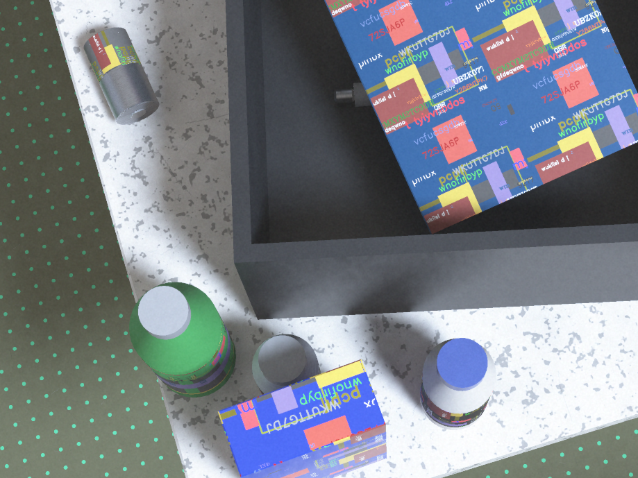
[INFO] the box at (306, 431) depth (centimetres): 90.3
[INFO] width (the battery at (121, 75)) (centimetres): 3.2
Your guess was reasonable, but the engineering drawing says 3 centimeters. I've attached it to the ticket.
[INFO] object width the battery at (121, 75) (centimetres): 3
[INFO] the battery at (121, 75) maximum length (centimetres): 6.4
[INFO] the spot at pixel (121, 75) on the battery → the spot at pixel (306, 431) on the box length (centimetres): 31.4
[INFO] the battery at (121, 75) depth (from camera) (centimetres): 105.3
